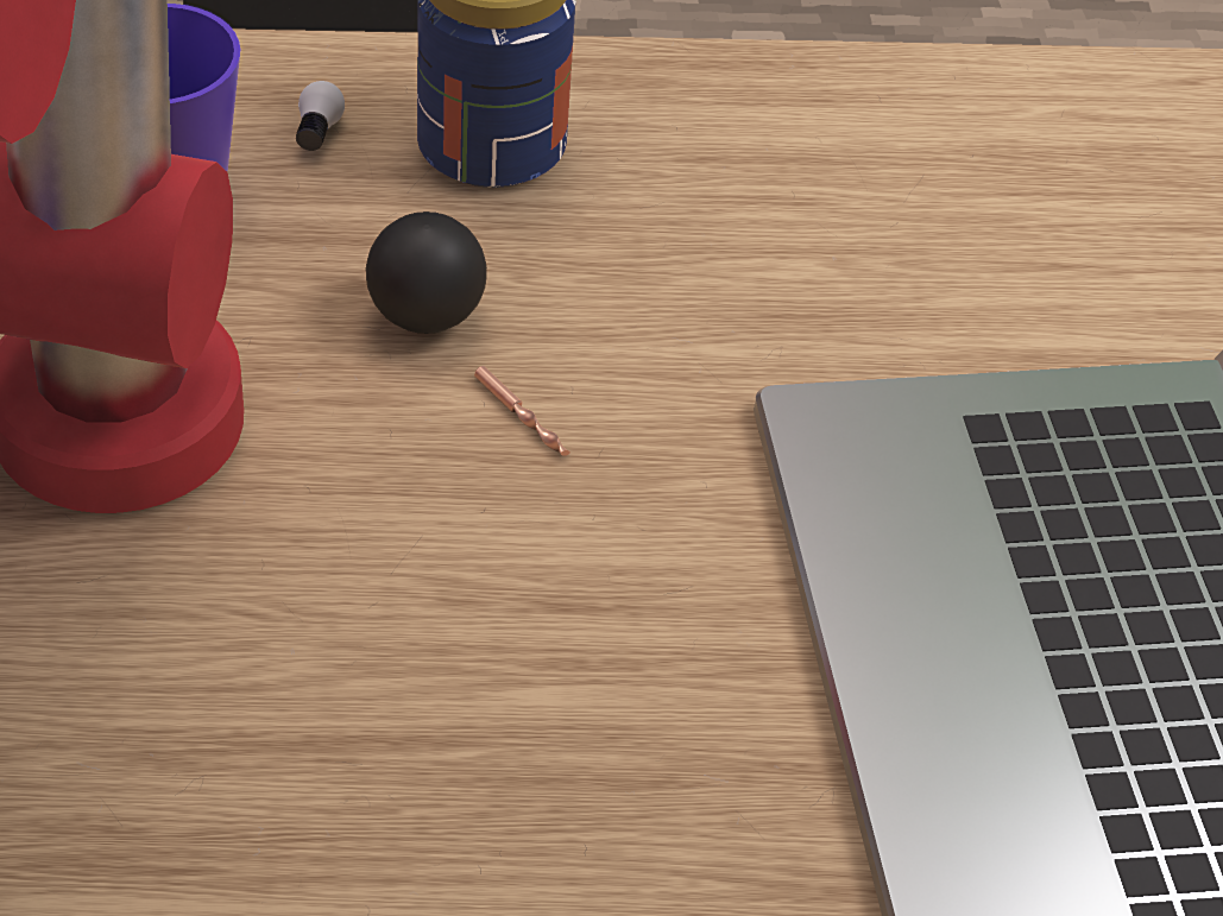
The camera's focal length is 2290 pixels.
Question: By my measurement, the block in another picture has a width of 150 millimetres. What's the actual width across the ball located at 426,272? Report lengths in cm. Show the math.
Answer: Distance ≈ 101.9 cm
Edges: (366, 272), (486, 272)
Span in pixels = 486 - 366 = 120 px
Physical span = distance · span in pixels / focal length = 101.9 · 120 / 2290 = 5.3 cm
